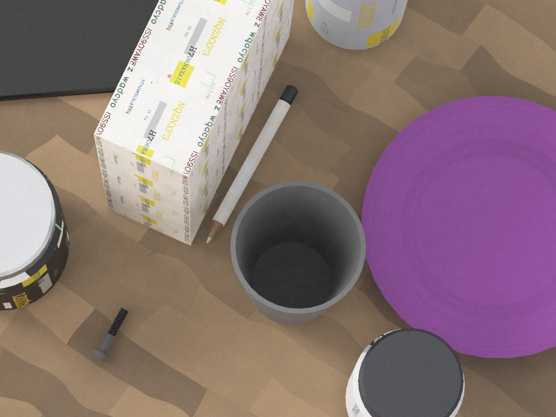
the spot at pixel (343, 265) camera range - 1.39 metres
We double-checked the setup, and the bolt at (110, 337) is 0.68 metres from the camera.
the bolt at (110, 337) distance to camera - 0.68 metres
